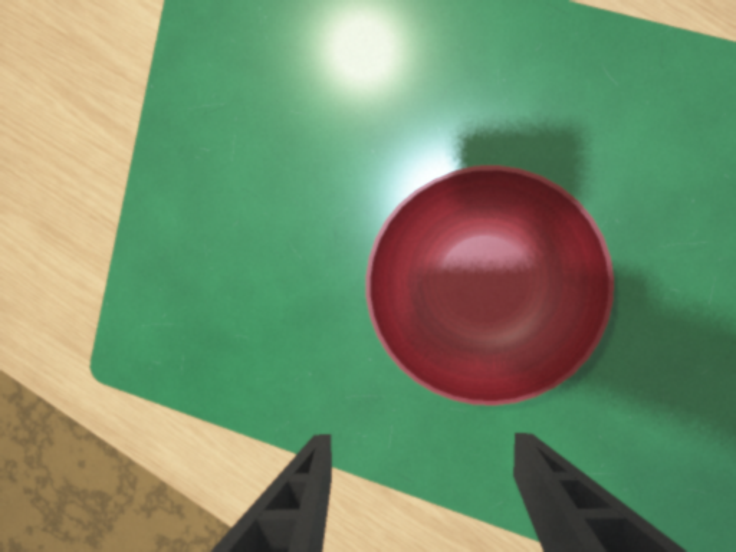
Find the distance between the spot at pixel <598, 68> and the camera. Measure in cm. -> approximately 39.6 centimetres
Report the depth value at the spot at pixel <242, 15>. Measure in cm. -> approximately 43.2 centimetres
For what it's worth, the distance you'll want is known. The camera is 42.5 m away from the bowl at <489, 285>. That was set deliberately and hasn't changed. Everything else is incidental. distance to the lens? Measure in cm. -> 42.5 m can't be right. It looks like about 42.5 centimetres.
